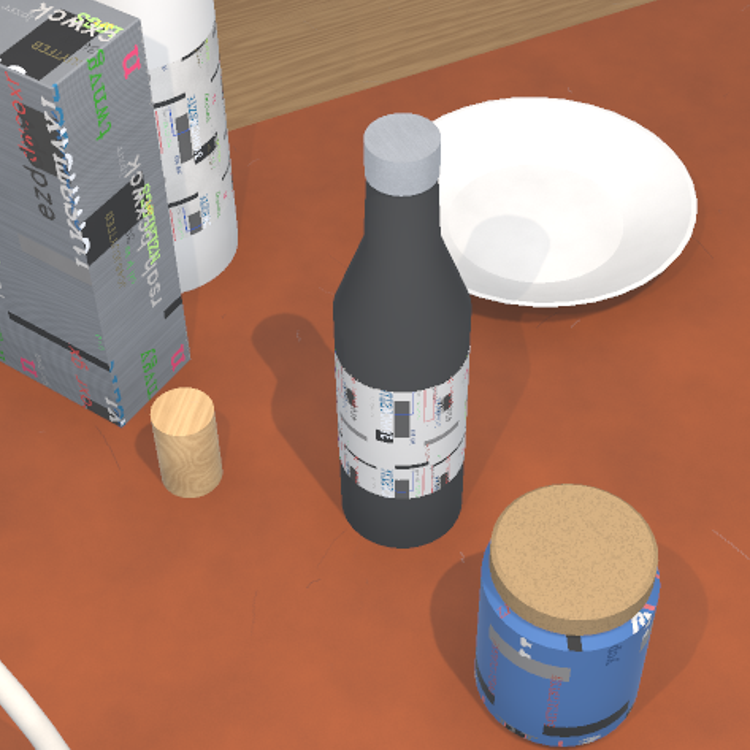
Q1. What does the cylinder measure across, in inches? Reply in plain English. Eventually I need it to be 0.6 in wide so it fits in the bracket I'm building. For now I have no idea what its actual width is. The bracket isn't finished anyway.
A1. I'd put it at 1.2 in.

